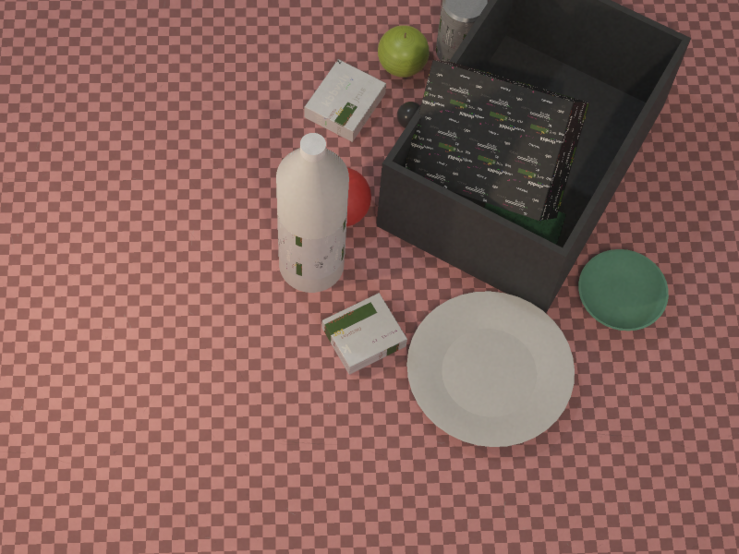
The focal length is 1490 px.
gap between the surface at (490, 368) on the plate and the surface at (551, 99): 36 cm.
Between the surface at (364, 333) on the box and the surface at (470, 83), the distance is 35 cm.
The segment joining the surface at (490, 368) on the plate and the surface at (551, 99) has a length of 36 cm.
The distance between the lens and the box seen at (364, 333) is 192 cm.
